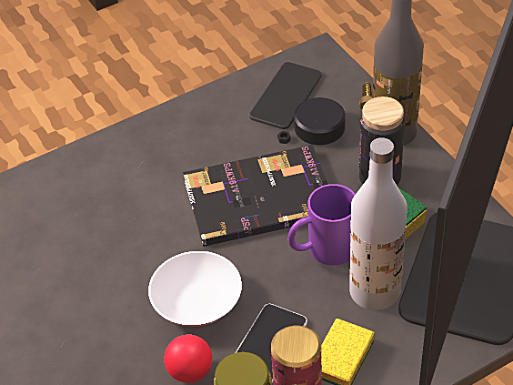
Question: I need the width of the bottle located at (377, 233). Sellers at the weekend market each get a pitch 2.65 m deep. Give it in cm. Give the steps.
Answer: Distance from the camera ≈ 152.6 cm
Endpoints: (351, 223), (405, 224)
Span in pixels = sqrt((405 - 351)^2 + (224 - 223)^2) = 54 px
Focal length ≈ 1130 px
Real span = distance from the camera * span in pixels / focal length = 152.6 * 54 / 1130 = 7.3 cm
